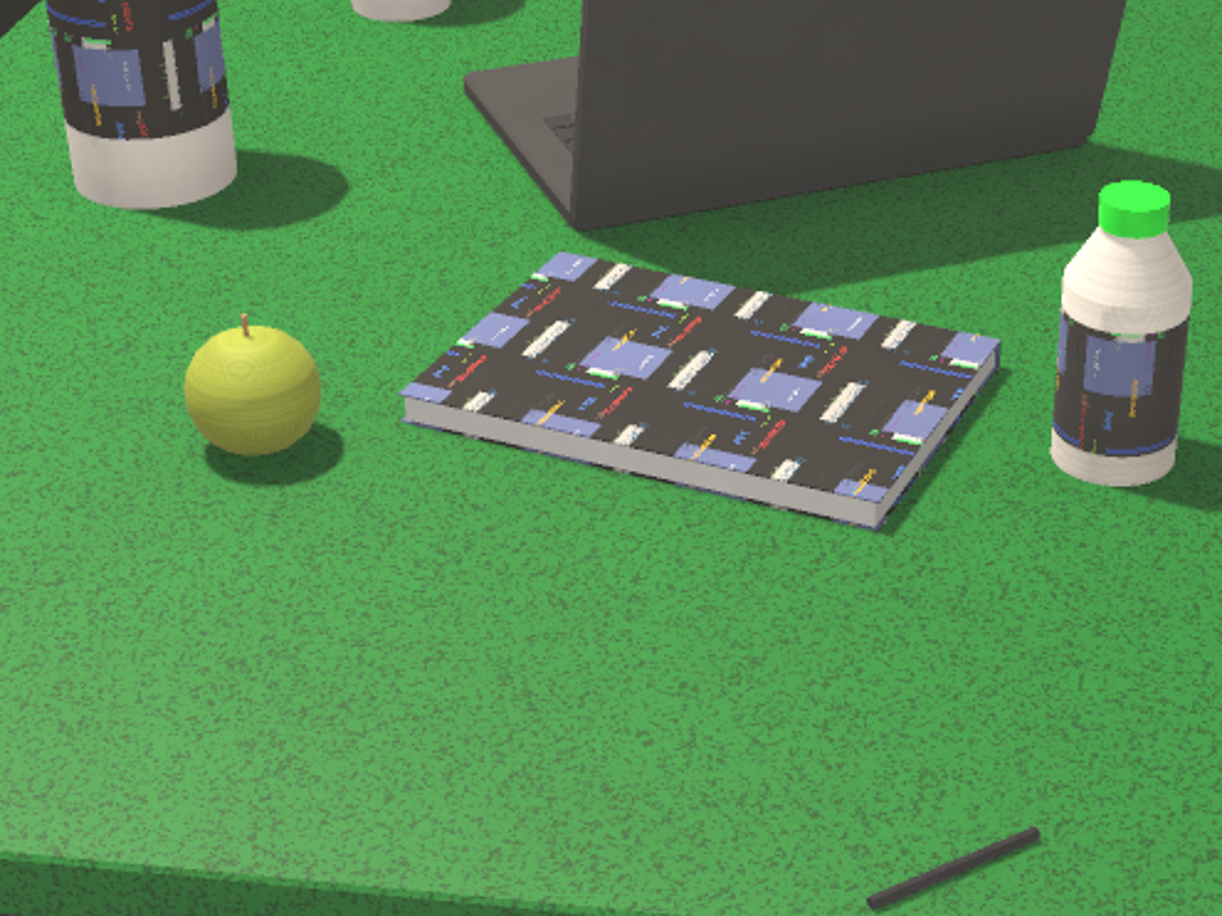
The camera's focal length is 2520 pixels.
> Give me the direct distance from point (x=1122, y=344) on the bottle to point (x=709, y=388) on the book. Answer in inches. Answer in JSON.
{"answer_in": 7.8}
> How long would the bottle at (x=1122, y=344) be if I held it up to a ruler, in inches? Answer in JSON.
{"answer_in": 5.3}
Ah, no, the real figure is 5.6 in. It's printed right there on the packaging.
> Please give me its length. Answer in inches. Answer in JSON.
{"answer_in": 5.6}
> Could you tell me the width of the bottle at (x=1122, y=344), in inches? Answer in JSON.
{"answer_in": 2.3}
